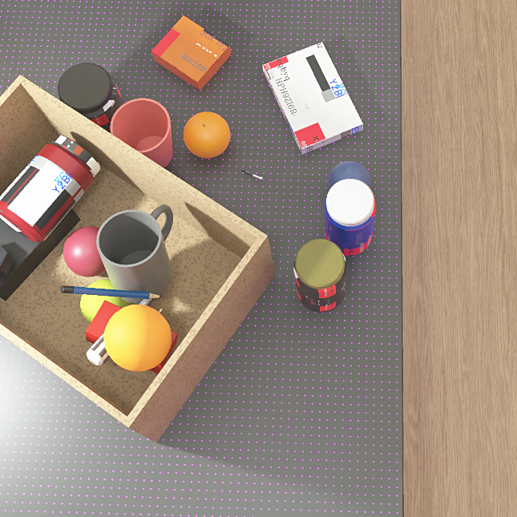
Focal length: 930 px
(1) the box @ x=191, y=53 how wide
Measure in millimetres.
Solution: 93 mm
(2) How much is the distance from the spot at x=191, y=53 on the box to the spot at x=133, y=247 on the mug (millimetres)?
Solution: 309 mm
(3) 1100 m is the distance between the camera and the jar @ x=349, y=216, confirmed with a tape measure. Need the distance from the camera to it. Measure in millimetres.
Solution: I think there's been a mix-up: it looks like 1128 mm, not 1100 m.
